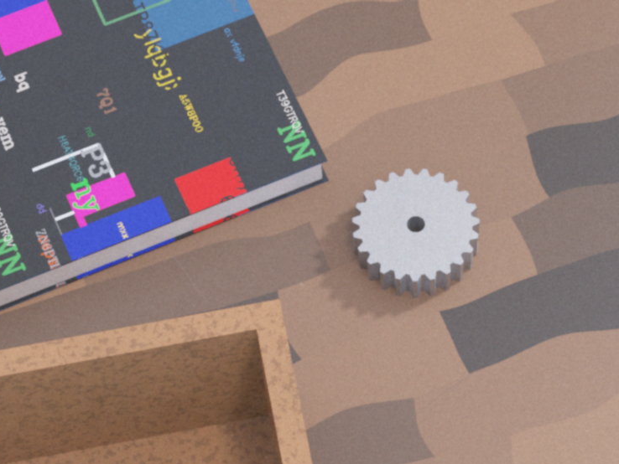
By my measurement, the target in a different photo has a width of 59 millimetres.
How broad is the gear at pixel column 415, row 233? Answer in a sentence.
Measured across, the gear at pixel column 415, row 233 comes to 45 millimetres.

